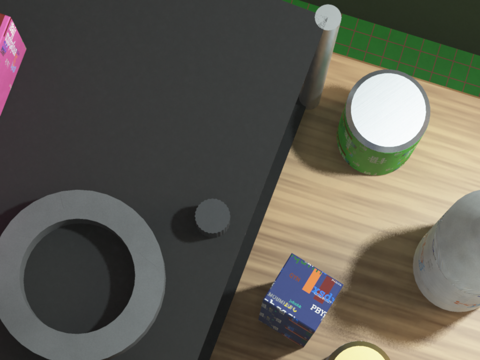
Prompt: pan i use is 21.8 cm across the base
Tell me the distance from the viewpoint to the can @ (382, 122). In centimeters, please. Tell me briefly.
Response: The depth is 136.4 centimeters.

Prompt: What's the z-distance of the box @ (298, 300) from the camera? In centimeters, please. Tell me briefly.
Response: That's 126.4 centimeters.

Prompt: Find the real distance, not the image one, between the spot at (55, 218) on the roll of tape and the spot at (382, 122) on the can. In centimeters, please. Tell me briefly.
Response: Somewhere around 31.5 centimeters.

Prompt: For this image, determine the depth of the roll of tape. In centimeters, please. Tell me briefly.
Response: Around 116.3 centimeters.

